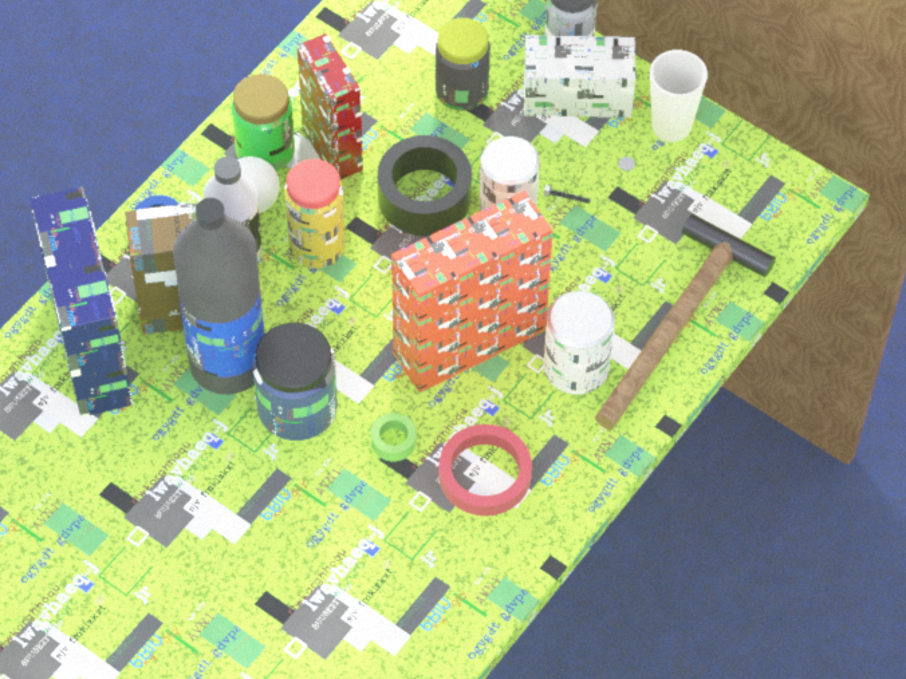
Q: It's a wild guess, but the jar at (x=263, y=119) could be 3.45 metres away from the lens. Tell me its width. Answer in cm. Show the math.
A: Distance from the camera ~ 318.9 cm
Edge pixels: (234, 124), (293, 120)
Size in the image = sqrt((293 - 234)**2 + (124 - 120)**2) = 59 px
Focal length ~ 2770 px
Actual size = distance from the camera * size in the image / focal length = 318.9 * 59 / 2770 = 6.8 cm
